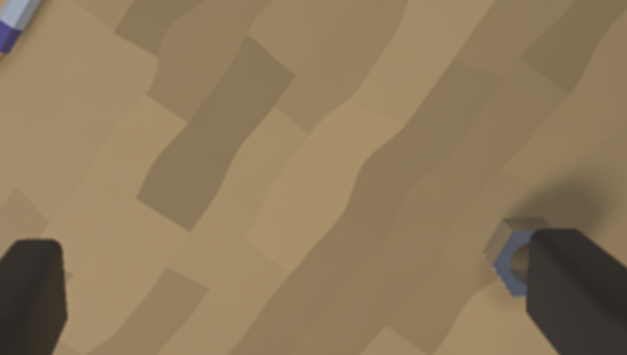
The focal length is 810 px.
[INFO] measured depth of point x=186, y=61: 294 mm
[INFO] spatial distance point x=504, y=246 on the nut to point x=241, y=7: 129 mm
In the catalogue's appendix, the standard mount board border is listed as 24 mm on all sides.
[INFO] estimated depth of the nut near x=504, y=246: 309 mm
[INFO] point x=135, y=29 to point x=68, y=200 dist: 72 mm
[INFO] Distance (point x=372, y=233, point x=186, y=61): 97 mm
